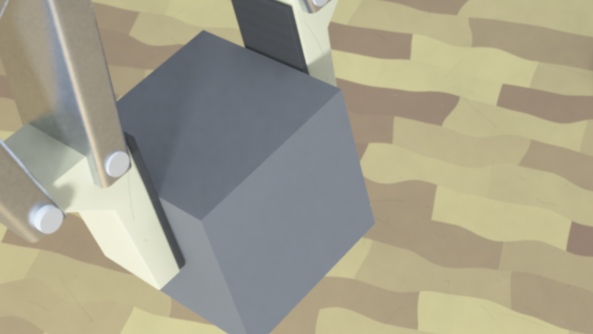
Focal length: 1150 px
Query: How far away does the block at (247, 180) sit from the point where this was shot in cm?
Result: 21cm
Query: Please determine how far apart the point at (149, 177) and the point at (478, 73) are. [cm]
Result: 52.7cm
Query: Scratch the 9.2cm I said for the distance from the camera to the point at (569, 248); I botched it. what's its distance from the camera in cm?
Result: 63cm
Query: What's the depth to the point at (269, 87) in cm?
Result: 22.6cm
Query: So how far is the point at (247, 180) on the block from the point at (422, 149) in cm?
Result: 47.3cm
